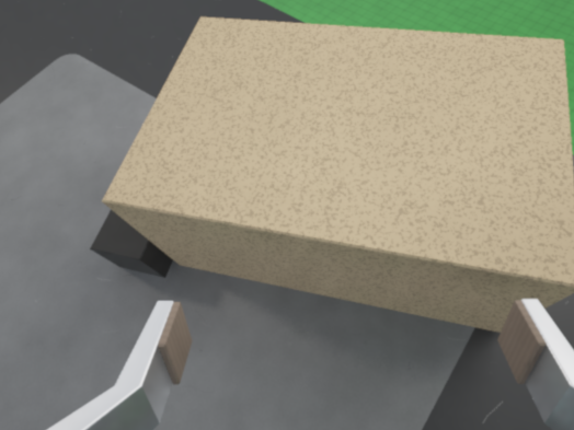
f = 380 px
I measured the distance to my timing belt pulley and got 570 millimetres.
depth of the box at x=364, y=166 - 156 millimetres.
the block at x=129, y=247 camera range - 219 millimetres.
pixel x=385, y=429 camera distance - 187 millimetres.
